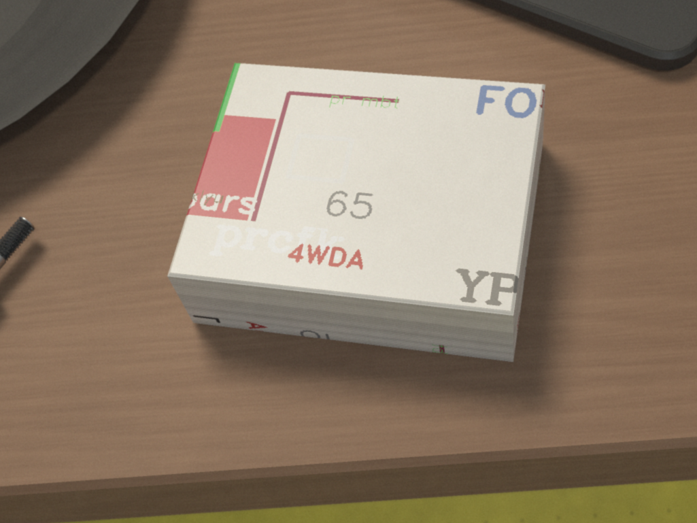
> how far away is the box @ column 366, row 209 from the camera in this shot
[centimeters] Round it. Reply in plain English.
28cm from the camera.
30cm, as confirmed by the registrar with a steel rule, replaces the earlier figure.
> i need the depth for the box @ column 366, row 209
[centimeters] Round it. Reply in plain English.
The answer is 30cm.
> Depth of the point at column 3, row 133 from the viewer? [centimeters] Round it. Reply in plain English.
37cm from the camera.
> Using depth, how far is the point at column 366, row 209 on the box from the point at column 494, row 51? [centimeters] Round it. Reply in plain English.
Straight line: 9cm.
